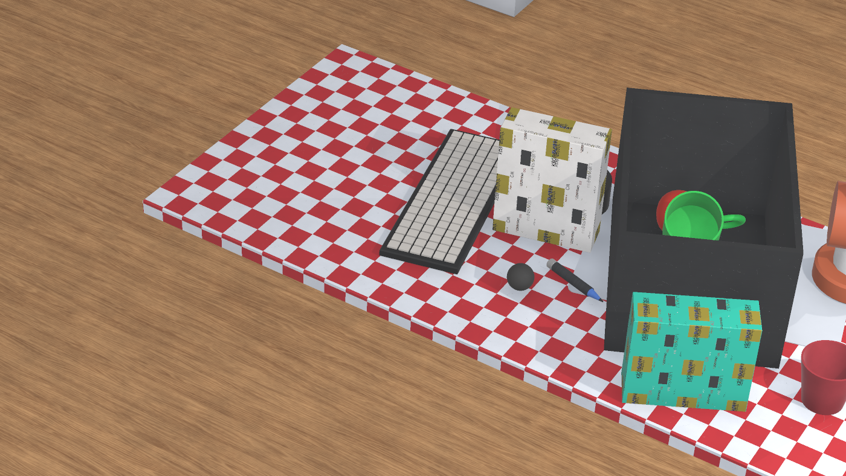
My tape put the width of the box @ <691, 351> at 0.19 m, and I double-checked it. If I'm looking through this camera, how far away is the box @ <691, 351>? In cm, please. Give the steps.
True span ~ 19.0 cm (as stated)
Edge pixels: (625, 347), (757, 356)
Apparent span = sqrt((757 - 625)**2 + (356 - 347)**2) = 132 px
Focal length ~ 1830 px
Distance = focal length * true span / apparent span = 1830 * 19.0 / 132 = 263.4 cm
